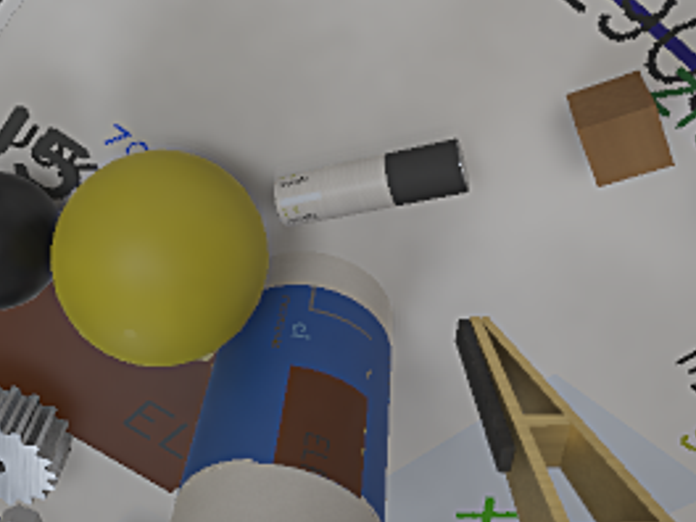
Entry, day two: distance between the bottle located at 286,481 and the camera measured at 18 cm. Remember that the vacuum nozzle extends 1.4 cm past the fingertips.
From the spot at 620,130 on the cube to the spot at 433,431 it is 13 cm.
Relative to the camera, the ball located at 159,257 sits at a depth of 18 cm.
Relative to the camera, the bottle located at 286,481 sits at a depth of 18 cm.
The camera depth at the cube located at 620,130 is 19 cm.
